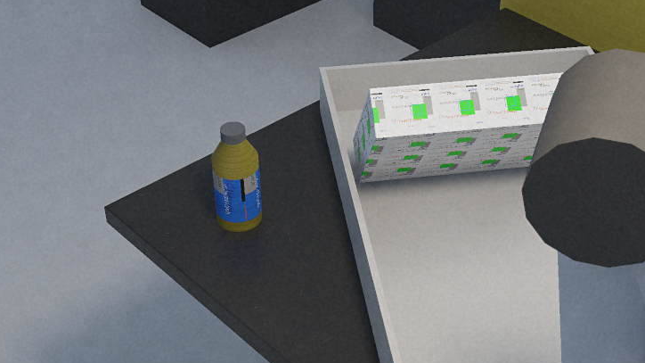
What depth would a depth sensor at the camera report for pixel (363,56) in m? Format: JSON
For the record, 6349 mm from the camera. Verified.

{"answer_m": 6.349}

